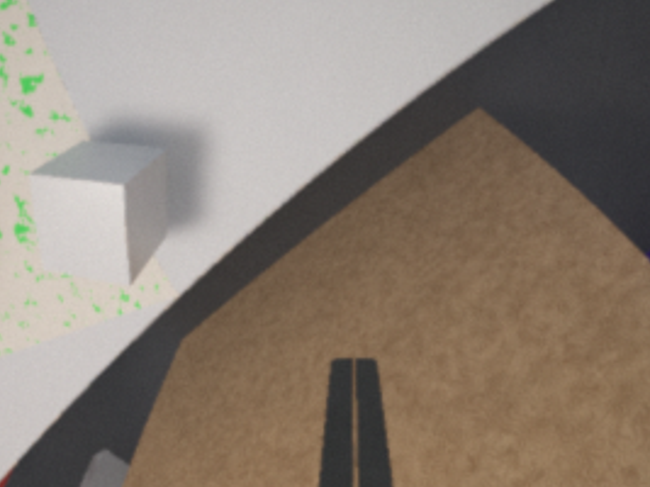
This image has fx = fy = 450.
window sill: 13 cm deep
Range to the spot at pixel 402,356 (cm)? Approximately 54 cm.
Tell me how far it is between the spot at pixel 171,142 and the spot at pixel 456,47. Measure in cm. Somewhere around 15 cm.
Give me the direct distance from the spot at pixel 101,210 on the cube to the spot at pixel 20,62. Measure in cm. Approximately 12 cm.
